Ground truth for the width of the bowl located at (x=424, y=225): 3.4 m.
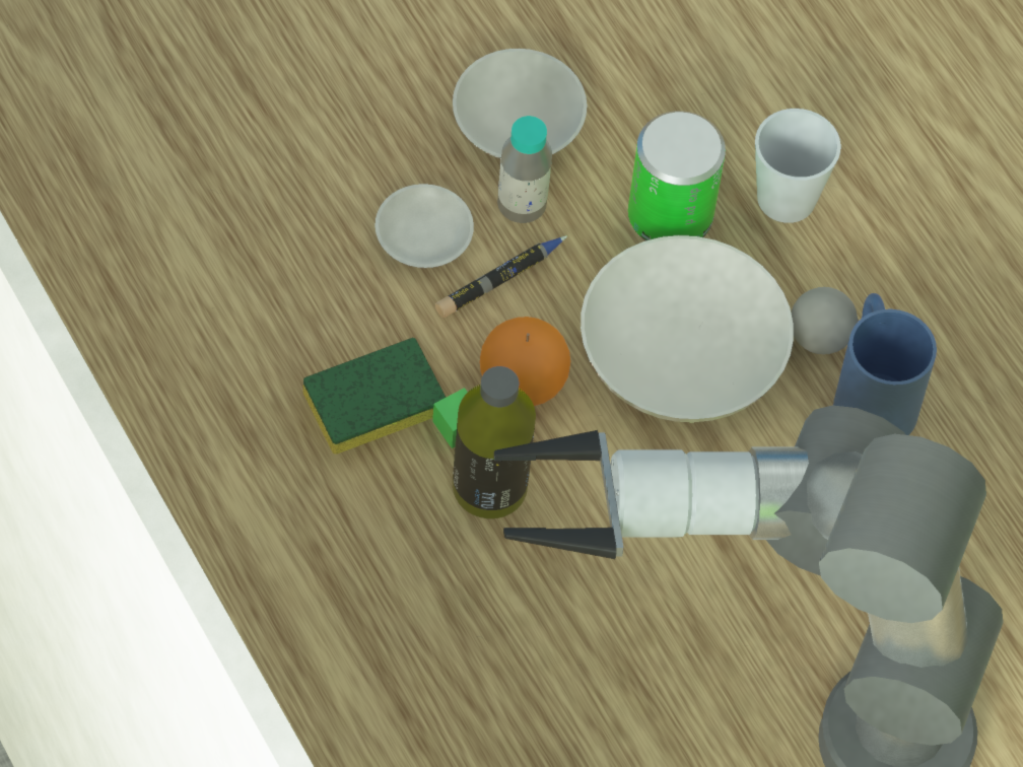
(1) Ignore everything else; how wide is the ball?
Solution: roughly 0.05 m
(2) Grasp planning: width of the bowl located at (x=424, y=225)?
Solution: About 0.08 m, going by the photo. Is 3.4 m a typo?
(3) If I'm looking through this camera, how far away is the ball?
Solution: roughly 3.22 m
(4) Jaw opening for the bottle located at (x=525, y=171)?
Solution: roughly 0.04 m
